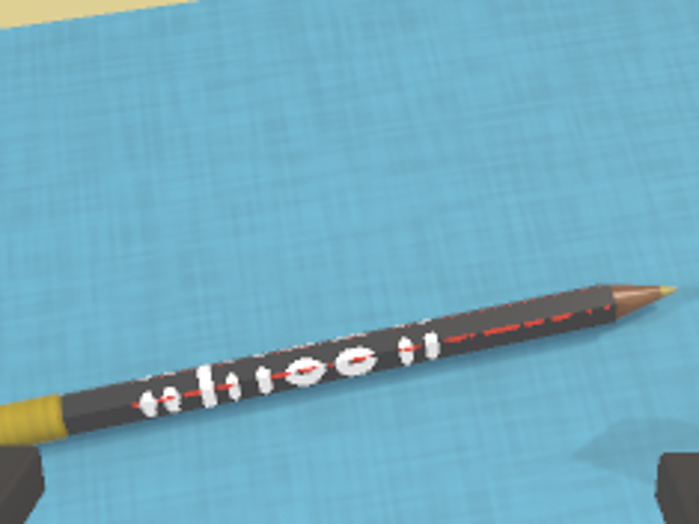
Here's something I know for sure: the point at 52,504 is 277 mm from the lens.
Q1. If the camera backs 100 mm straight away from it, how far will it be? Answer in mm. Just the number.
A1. 377

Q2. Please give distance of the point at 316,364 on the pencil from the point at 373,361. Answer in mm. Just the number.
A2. 15

